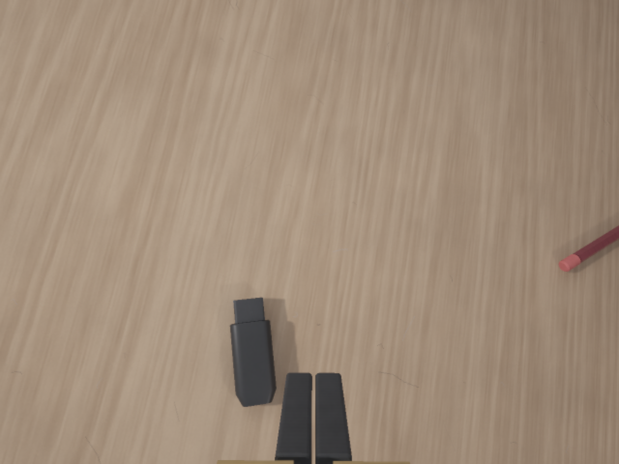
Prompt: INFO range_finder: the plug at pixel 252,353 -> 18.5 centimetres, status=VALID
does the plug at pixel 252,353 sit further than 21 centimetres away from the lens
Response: No.

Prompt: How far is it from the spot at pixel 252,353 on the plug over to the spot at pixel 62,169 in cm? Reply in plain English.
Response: Straight-line distance, the spot at pixel 252,353 on the plug to the spot at pixel 62,169: 11.2 centimetres.

